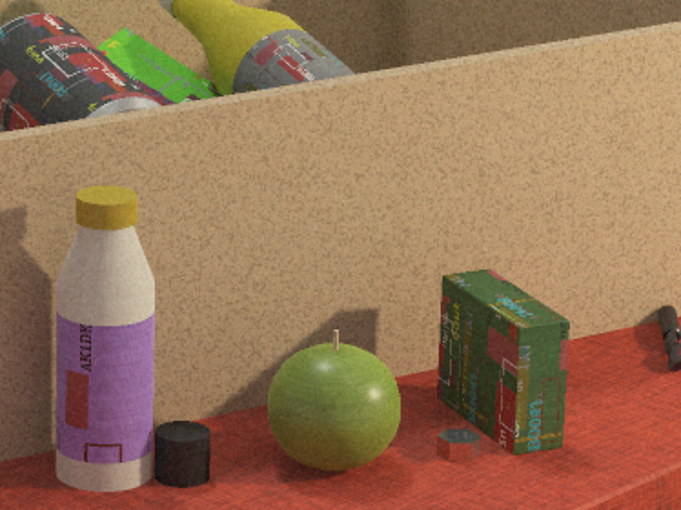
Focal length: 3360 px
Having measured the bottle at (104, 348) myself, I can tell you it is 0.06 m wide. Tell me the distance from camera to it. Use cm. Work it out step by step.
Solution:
True size = 6.0 cm (your figure)
Opposite edges: (57, 338), (153, 338)
Size in the image = 153 − 57 = 96 px
Depth = focal length × true size ÷ size in the image = 3360 × 6.0 ÷ 96 = 210.0 cm
